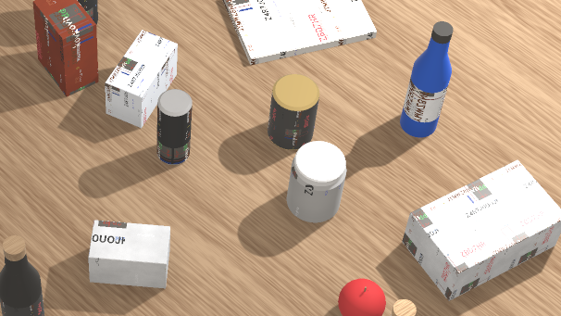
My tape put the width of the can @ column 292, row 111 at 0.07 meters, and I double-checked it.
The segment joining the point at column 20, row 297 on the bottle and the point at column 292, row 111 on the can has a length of 0.53 meters.
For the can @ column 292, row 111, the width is 0.07 meters.
